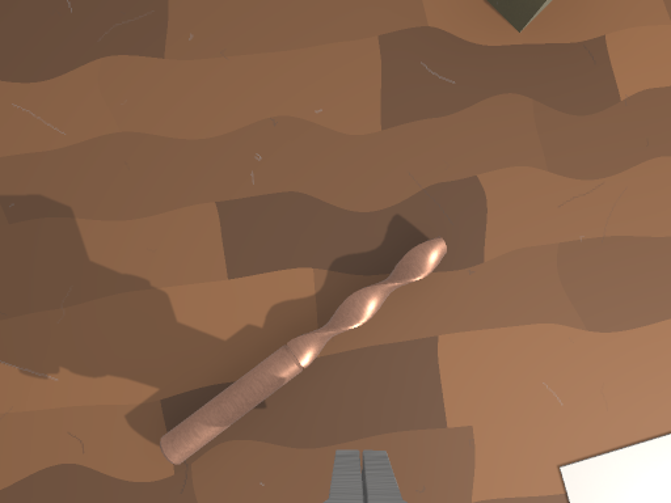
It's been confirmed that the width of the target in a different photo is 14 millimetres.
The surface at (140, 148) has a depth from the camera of 169 millimetres.
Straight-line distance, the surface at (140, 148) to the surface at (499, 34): 135 millimetres.
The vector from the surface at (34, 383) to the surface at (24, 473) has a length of 29 millimetres.
